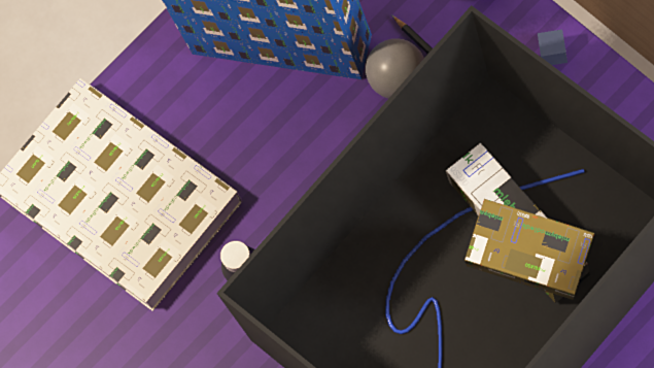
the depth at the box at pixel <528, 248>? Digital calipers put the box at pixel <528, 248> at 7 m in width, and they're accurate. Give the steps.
7 m can't be right, so I'll go by the picture.
Real size ≈ 7.1 cm
Endpoints: (518, 281), (539, 215)
Apparent size = √((539 - 518)² + (281 - 215)²) = 69 px
Focal length ≈ 2210 px
Depth = focal length × real size / apparent size = 2210 × 7.1 / 69 = 227.4 cm
